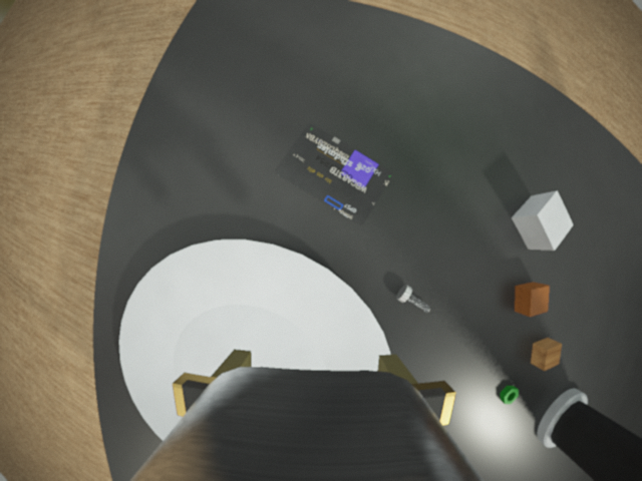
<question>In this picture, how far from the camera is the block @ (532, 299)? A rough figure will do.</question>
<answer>Close to 8 inches.</answer>
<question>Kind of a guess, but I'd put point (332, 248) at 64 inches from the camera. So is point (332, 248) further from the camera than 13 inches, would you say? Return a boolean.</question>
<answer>false</answer>
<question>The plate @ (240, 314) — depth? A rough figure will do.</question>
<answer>It's about 9 inches away.</answer>
